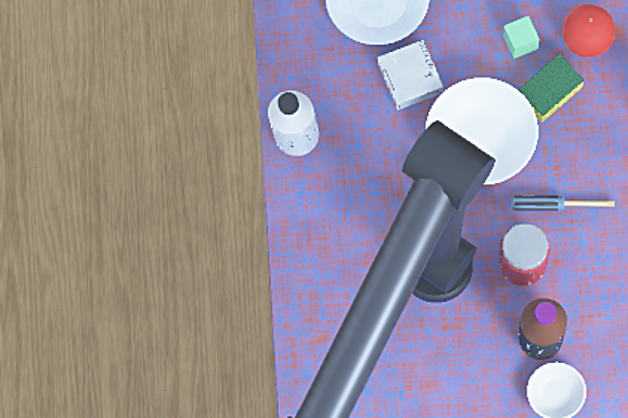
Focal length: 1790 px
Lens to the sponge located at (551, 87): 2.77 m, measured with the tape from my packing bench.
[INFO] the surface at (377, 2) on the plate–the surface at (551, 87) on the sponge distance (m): 0.31
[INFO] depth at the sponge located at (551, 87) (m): 2.77
